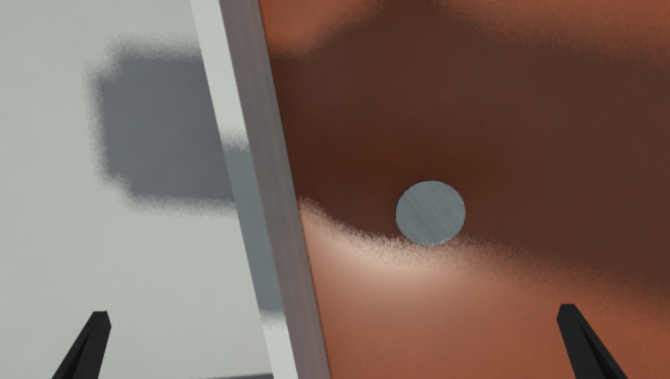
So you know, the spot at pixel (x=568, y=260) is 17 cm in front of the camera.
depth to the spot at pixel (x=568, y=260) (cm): 17
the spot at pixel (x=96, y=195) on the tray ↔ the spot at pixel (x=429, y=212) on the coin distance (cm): 8
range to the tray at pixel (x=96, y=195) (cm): 17
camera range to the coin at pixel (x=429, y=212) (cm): 17
